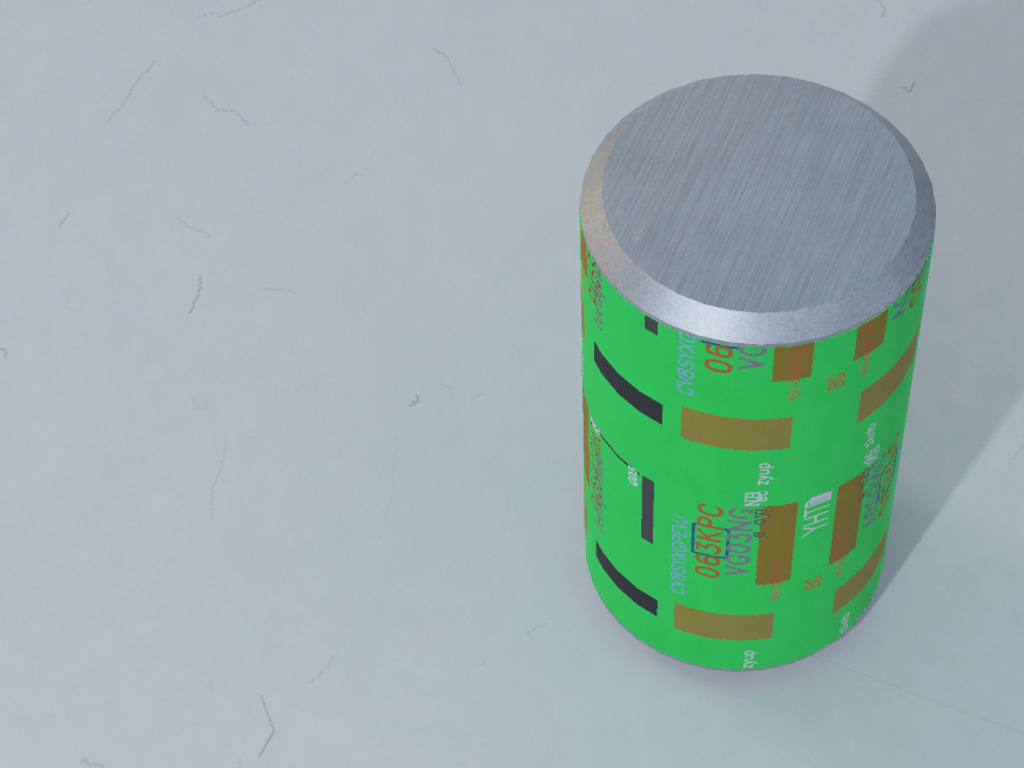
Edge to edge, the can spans 6 centimetres.
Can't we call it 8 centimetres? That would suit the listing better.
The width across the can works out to 6 centimetres.
